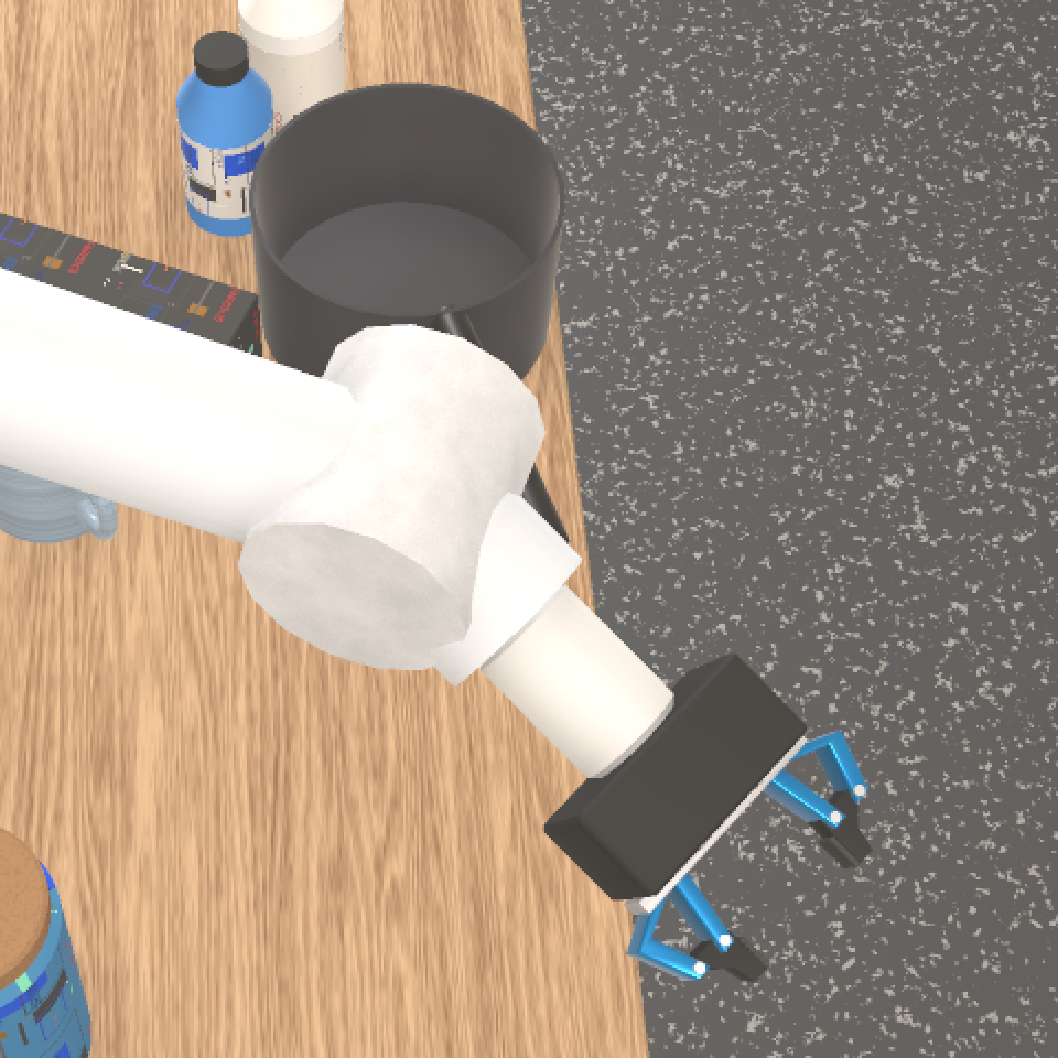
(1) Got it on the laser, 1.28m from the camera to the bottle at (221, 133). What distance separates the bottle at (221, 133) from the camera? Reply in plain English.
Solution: The bottle at (221, 133) has a depth from the camera of 1.28m.
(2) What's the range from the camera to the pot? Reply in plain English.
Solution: In camera coordinates, the pot has a depth of 1.35m.
